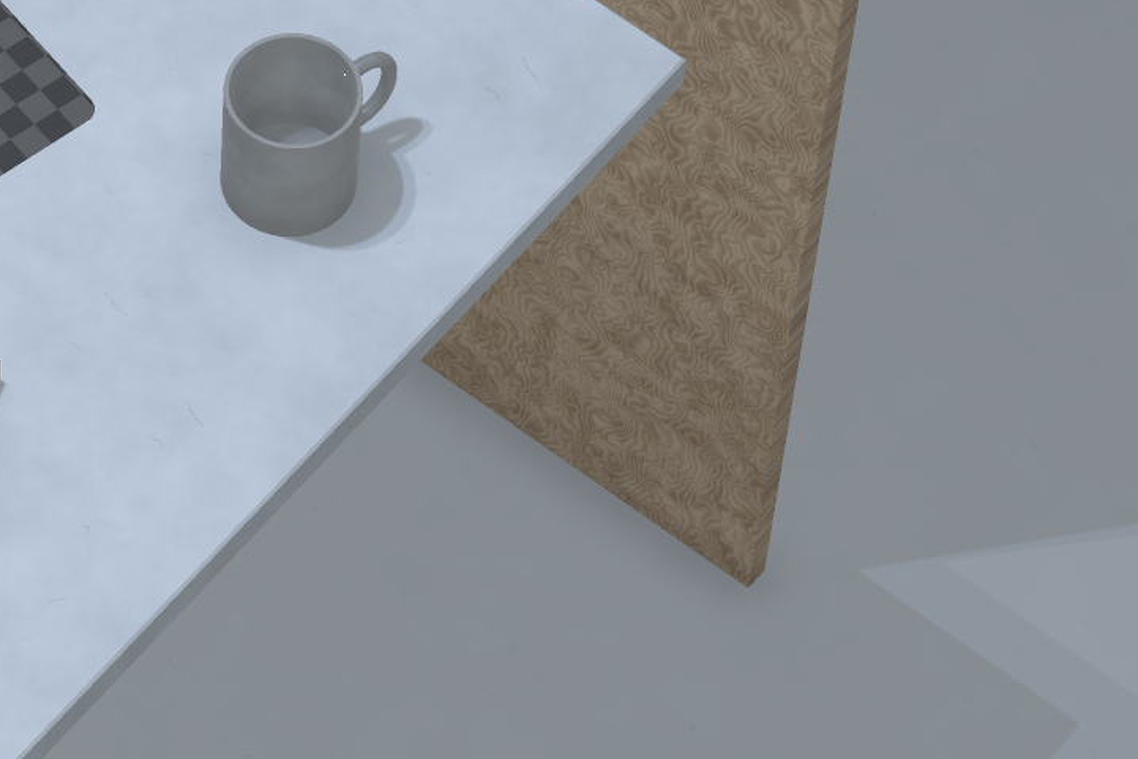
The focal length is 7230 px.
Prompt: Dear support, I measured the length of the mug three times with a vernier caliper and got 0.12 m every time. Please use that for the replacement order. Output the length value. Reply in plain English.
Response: It's 0.12 m, as stated.

